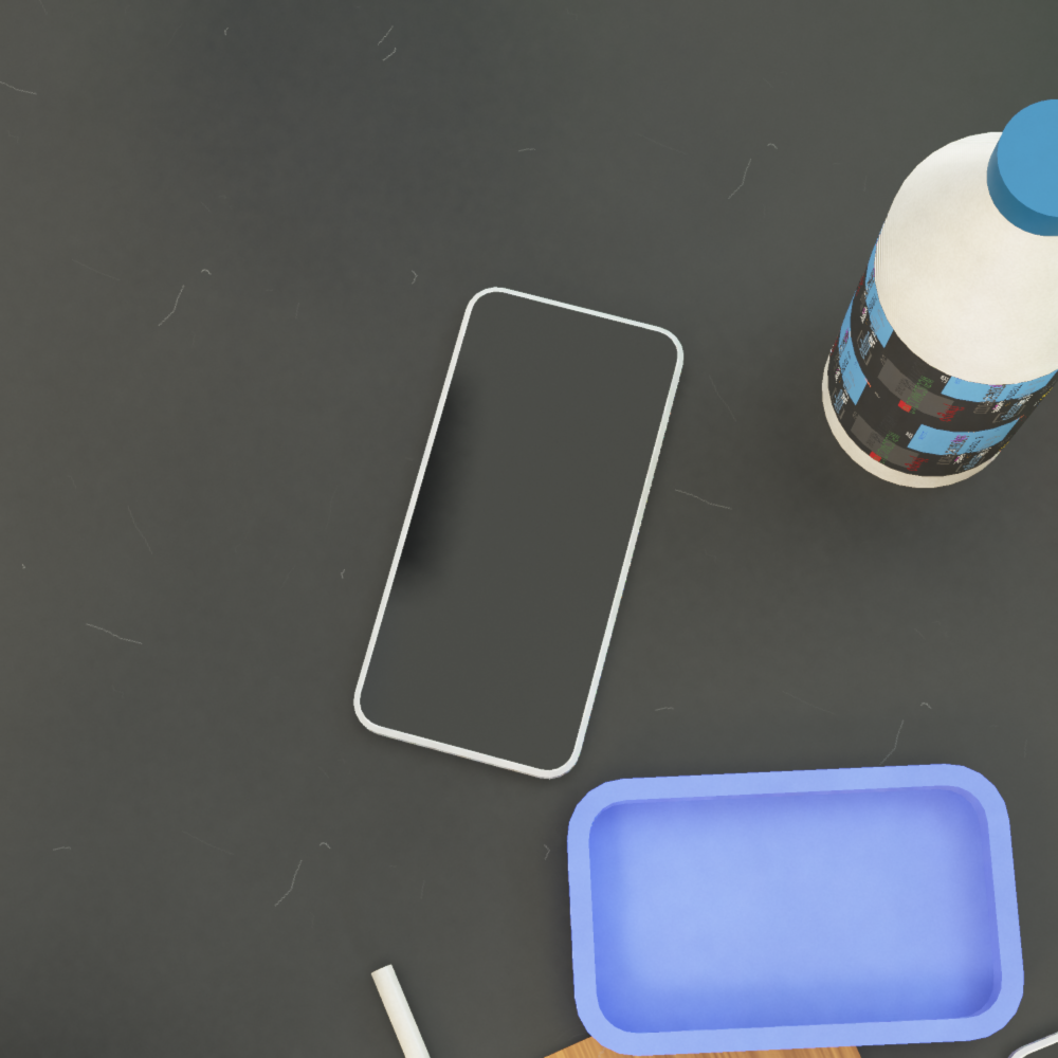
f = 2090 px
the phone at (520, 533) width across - 7.3 centimeters
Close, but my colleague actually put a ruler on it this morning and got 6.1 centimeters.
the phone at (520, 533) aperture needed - 6.1 centimeters
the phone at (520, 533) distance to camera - 56.2 centimeters
